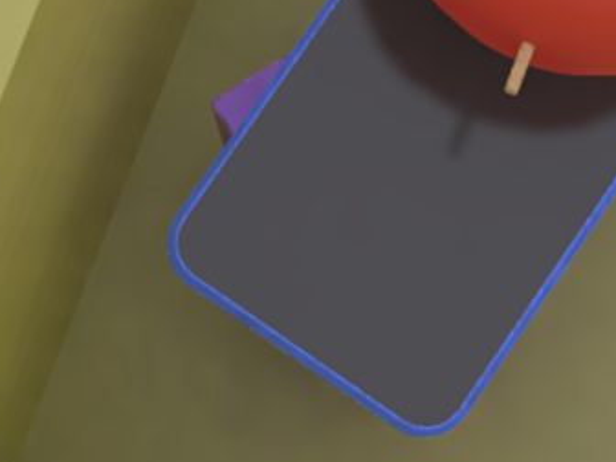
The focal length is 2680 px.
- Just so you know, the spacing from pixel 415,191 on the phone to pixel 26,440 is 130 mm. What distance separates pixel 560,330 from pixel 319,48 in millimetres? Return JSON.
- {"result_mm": 112}
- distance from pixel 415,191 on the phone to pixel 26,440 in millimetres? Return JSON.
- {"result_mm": 130}
